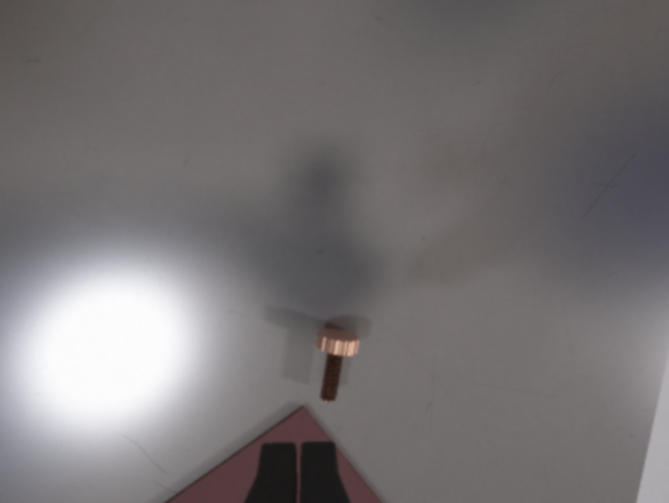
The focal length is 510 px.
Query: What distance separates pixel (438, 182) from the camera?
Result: Approximately 6.8 in
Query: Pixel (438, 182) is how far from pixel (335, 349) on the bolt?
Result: Approximately 2.6 in
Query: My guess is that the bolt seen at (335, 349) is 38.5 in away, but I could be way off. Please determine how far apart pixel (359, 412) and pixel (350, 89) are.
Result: Approximately 4.4 in
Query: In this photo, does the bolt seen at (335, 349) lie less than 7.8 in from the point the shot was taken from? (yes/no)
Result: Yes
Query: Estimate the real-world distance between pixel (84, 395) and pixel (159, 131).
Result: Approximately 3.9 in
